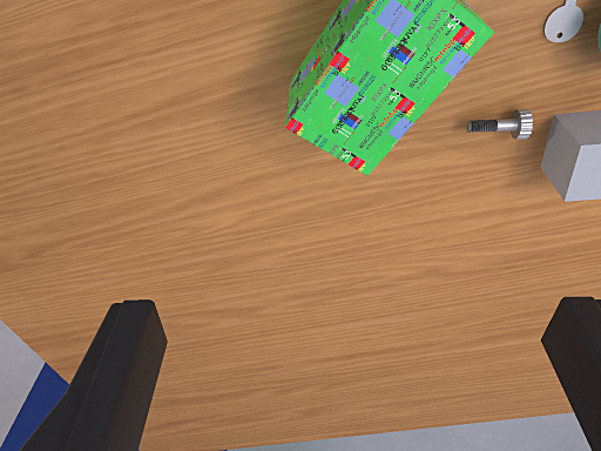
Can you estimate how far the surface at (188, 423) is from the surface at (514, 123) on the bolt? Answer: 632 mm
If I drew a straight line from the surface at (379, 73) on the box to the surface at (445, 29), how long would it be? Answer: 43 mm
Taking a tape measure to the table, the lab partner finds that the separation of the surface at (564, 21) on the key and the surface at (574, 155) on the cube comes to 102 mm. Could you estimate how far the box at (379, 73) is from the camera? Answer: 296 mm
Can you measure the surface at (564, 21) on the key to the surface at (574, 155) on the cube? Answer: 102 mm
